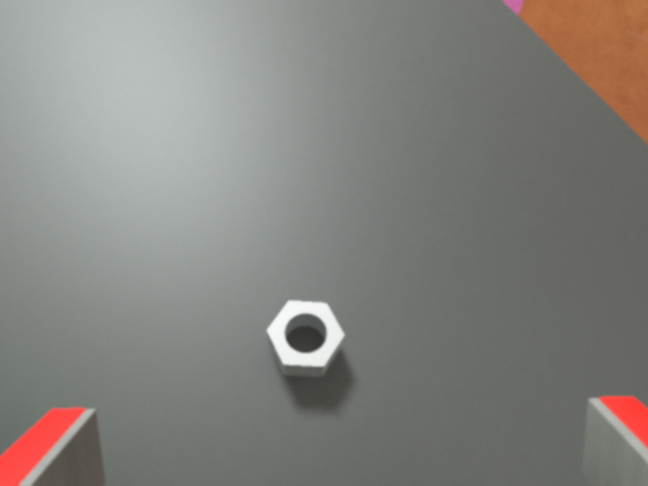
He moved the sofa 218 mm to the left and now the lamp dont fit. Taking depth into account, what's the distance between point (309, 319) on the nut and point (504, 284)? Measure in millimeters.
Somewhere around 90 mm.

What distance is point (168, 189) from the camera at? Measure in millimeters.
252 mm or so.

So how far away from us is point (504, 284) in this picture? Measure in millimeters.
236 mm.

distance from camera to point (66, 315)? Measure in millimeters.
It's about 216 mm away.

